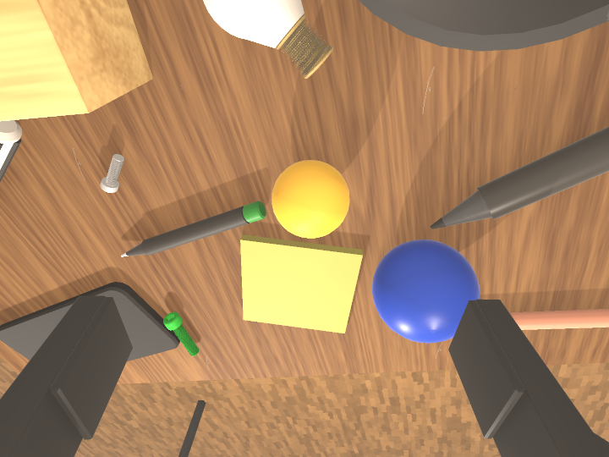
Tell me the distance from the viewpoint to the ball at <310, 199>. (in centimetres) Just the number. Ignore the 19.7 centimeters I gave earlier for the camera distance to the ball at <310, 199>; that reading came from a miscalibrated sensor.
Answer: 16.2
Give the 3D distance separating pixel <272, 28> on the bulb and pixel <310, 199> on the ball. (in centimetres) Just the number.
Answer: 7
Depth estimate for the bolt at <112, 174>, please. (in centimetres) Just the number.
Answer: 20
